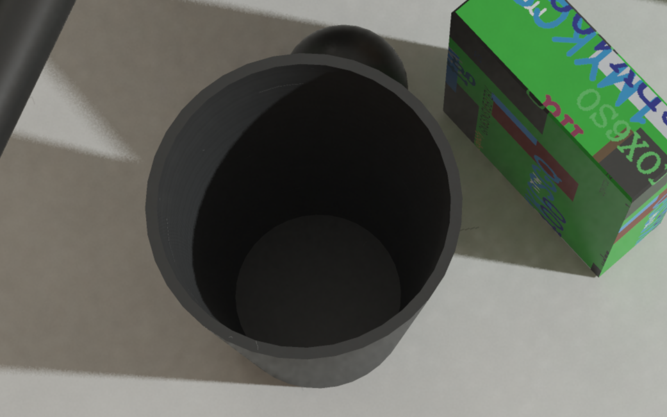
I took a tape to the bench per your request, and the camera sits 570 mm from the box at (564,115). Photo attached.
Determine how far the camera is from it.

570 mm

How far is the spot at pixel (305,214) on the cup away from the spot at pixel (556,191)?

roughly 89 mm

